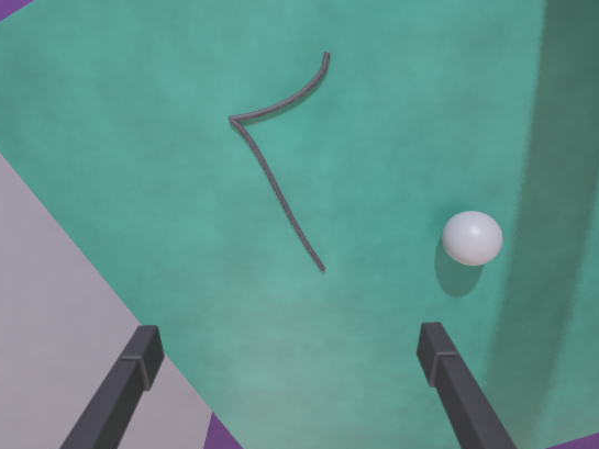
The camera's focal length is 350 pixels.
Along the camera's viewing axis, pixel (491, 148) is 35.1 centimeters out.
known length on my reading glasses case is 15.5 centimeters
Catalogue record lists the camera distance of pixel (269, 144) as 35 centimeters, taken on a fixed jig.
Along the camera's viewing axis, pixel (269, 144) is 35 centimeters out.
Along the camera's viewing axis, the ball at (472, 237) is 33.9 centimeters out.
